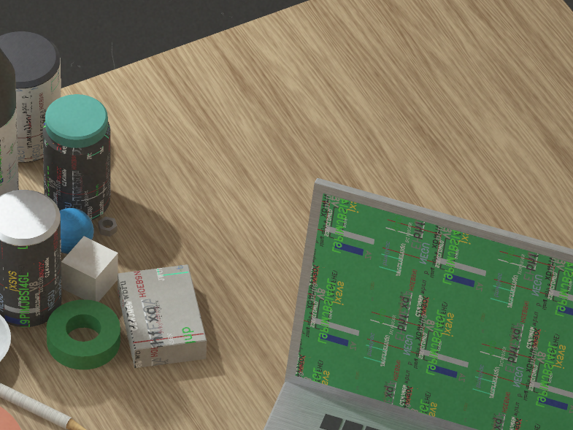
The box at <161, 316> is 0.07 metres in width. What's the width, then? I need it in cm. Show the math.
True size = 7.0 cm (your figure)
No estimate is needed, so the answer is 7.0 cm.
